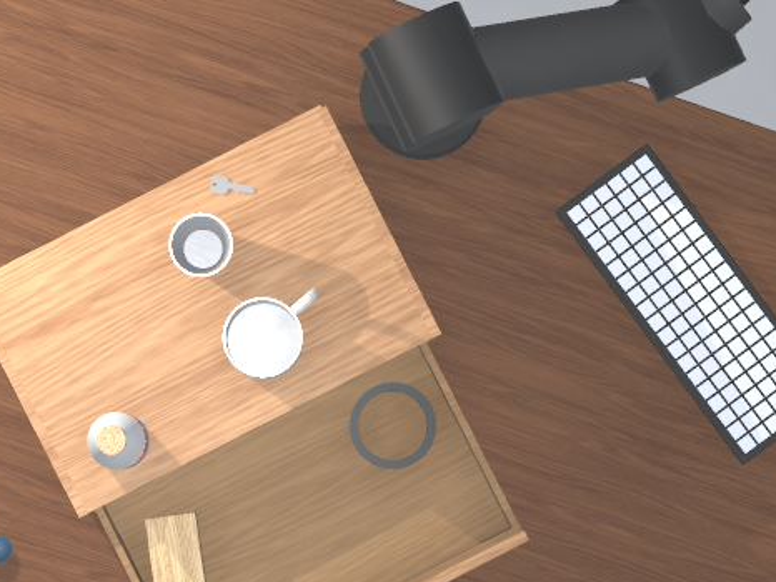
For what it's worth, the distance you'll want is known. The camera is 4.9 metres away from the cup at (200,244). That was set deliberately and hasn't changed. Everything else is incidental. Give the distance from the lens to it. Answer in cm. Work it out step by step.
Depth ~ 490.0 cm (your figure)
No estimate is needed, so the answer is 490.0 cm.
